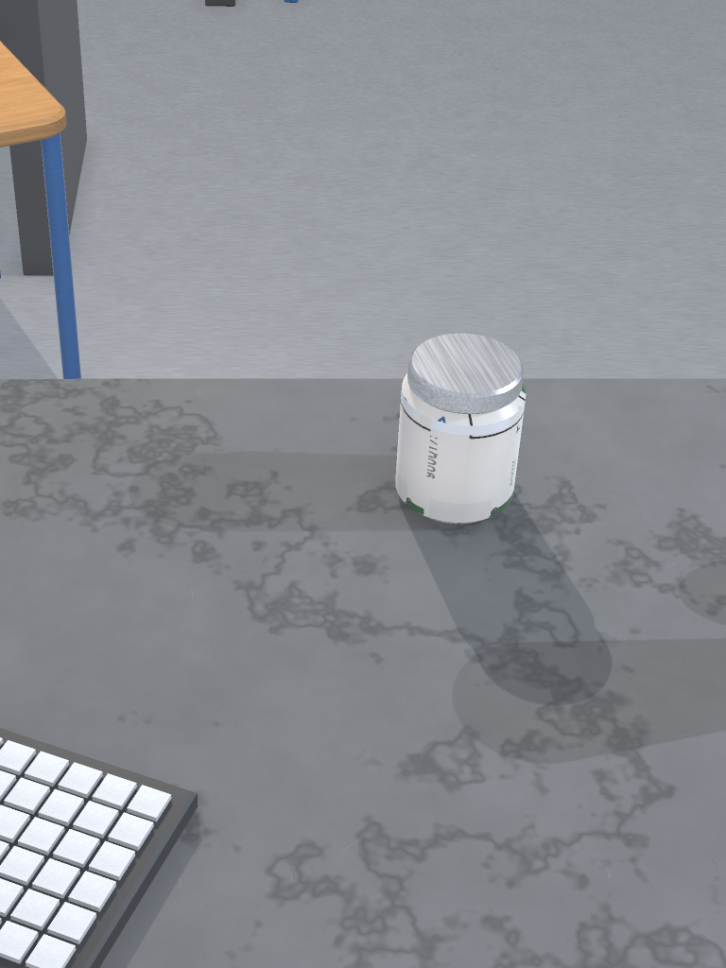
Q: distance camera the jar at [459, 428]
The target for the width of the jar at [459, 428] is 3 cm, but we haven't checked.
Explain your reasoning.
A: True span ≈ 7.4 cm
Edges: (399, 424), (520, 432)
Span in pixels = √((520 − 399)² + (432 − 424)²) = 121 px
Focal length ≈ 1540 px
Depth = focal length × true span / span in pixels = 1540 × 7.4 / 121 = 94.2 cm
